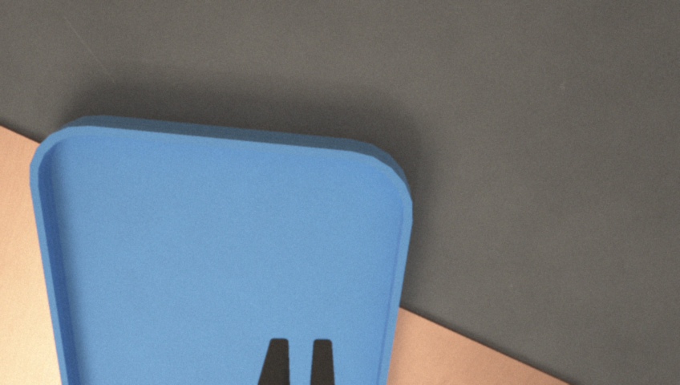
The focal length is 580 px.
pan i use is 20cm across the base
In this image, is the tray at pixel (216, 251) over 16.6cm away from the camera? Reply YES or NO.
YES
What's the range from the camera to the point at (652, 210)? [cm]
Roughly 25.3cm.
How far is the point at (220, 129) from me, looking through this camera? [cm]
Estimated at 23.9cm.
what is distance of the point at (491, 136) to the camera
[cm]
Approximately 24.2cm.
